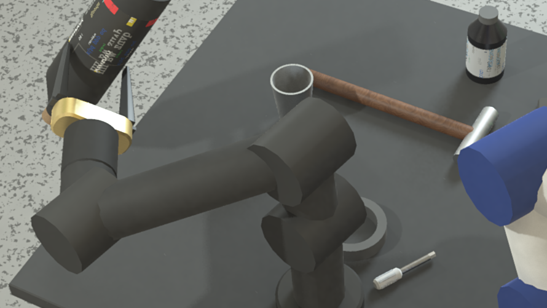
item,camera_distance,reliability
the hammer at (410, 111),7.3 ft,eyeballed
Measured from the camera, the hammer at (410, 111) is 7 ft away.
